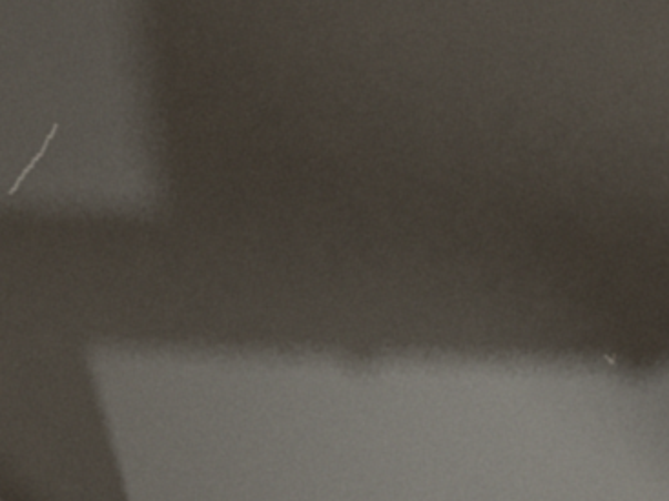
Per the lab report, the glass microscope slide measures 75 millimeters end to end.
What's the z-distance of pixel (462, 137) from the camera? 116 millimeters
